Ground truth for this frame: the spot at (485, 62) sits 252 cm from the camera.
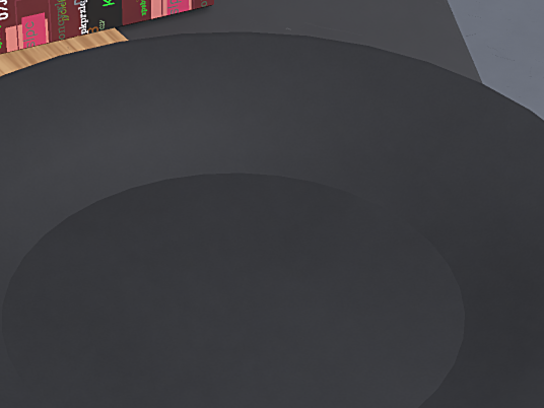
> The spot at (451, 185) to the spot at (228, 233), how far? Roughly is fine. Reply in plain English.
7 cm
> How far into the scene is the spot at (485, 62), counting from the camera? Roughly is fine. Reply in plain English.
The answer is 252 cm.
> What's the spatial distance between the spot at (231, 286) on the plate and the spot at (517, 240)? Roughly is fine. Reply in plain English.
Straight line: 9 cm.
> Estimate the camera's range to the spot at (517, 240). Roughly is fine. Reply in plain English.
78 cm from the camera.
